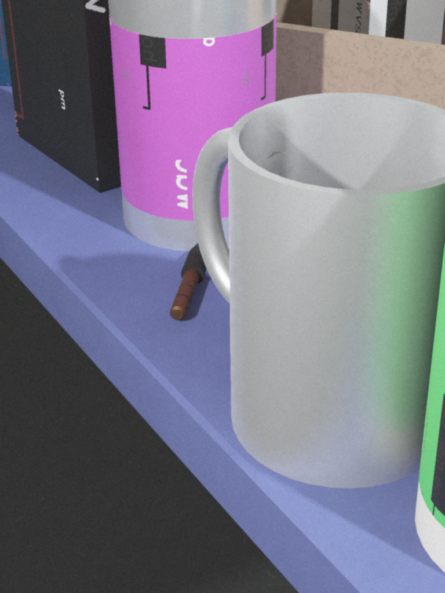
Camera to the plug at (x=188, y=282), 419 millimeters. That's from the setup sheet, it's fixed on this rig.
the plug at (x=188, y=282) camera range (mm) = 419
